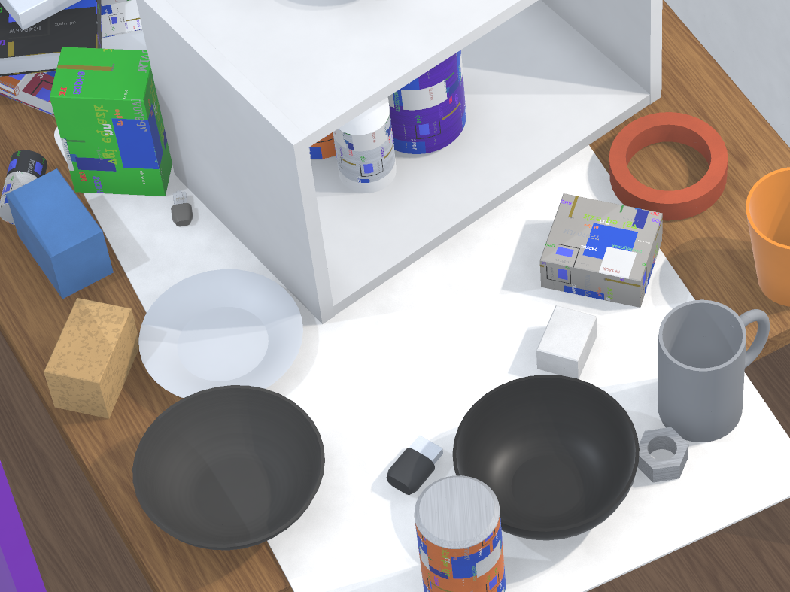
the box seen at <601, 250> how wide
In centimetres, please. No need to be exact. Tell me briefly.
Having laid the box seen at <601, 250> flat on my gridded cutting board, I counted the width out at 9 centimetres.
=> 9 centimetres wide.
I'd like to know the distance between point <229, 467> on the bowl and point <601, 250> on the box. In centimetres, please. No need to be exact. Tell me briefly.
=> Straight line: 35 centimetres.
